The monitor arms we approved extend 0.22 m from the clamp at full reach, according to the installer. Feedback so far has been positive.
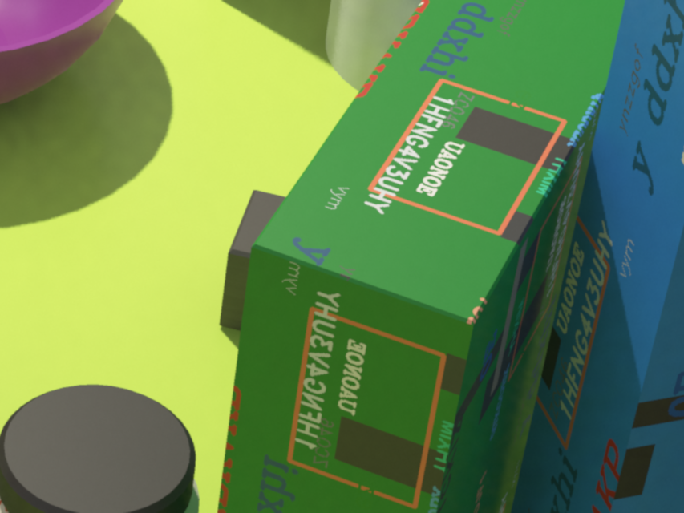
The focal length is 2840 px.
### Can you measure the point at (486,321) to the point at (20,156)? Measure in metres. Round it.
0.38

